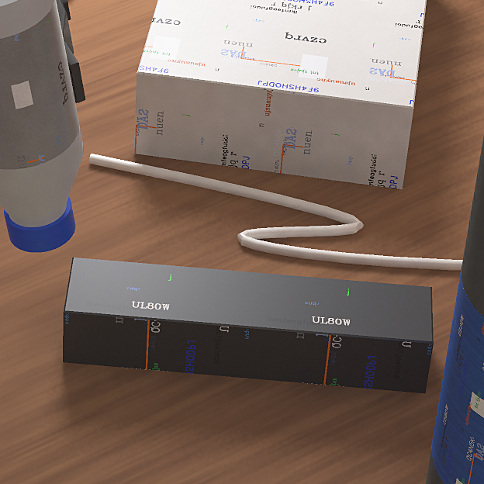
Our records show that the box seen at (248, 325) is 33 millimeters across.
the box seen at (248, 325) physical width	33 millimeters
